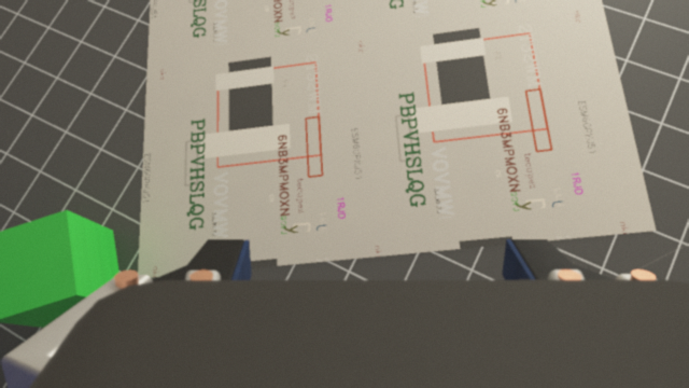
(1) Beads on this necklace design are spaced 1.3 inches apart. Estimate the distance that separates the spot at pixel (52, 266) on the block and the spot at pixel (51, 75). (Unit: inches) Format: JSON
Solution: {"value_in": 6.4}
